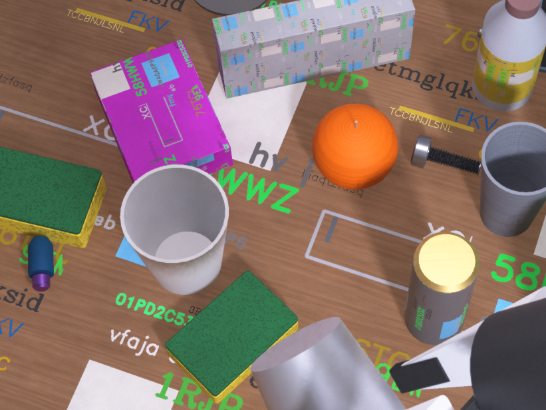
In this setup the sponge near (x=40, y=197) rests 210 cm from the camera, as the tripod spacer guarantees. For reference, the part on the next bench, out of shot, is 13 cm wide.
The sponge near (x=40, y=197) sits 210 cm from the camera.
